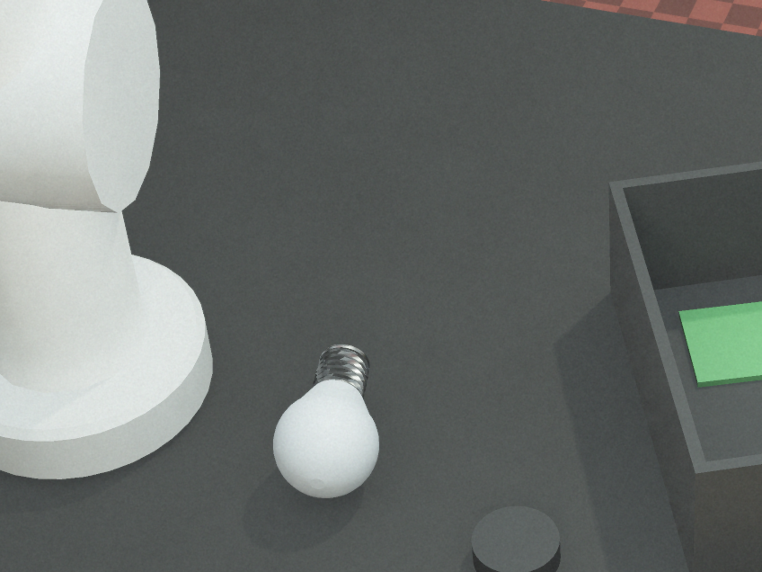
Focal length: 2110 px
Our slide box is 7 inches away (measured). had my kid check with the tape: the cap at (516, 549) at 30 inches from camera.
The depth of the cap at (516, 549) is 30 inches.
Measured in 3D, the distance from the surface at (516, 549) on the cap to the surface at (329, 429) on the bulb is 3 inches.
